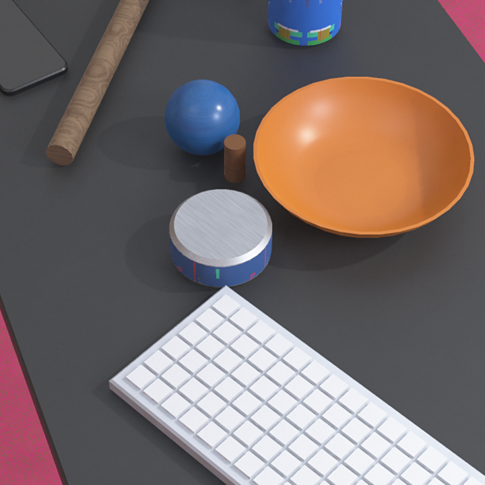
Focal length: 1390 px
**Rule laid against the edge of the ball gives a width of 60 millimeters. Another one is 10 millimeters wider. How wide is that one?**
70 millimeters

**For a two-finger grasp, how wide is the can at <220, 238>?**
83 millimeters

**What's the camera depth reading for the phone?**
1328 millimeters

